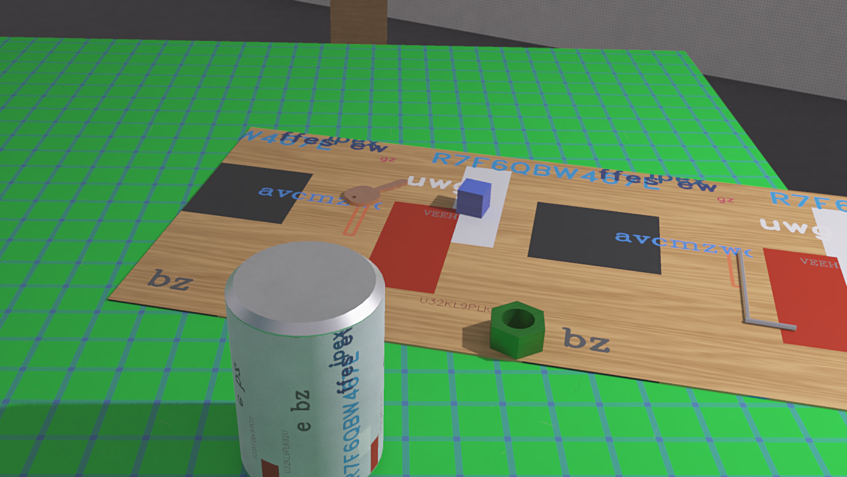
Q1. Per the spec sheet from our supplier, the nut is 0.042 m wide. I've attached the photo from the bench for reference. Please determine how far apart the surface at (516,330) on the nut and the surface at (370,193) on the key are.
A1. 0.271 m

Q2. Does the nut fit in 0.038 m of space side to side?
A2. No.

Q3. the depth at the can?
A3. The camera is 0.526 m from the can.

